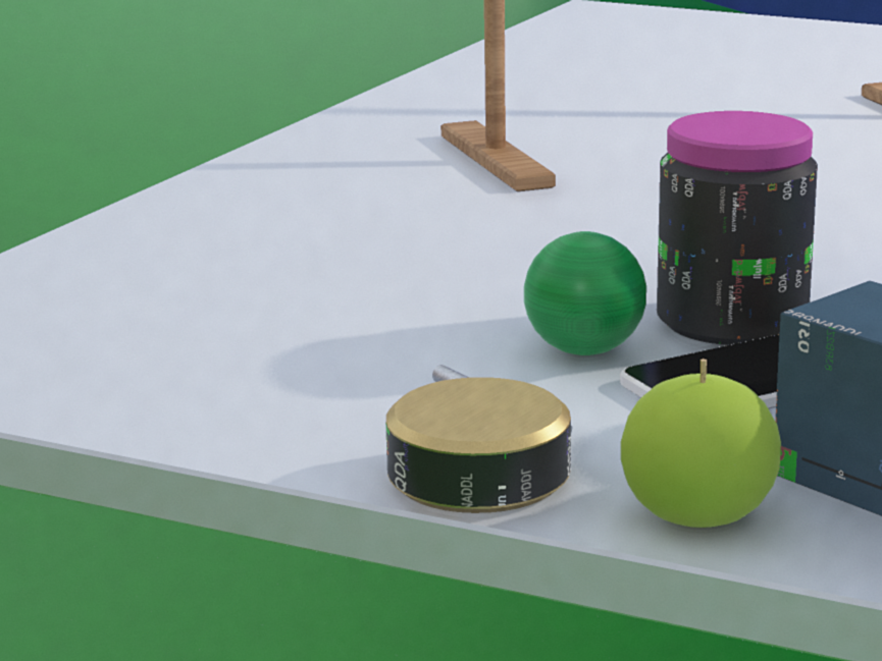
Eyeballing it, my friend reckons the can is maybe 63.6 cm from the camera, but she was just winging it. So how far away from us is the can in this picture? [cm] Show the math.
Real size ≈ 8.3 cm
Opposite edges: (386, 445), (570, 445)
Apparent size = 570 - 386 = 184 px
Focal length ≈ 1930 px
Depth = focal length * real size / apparent size = 1930 * 8.3 / 184 = 87.1 cm
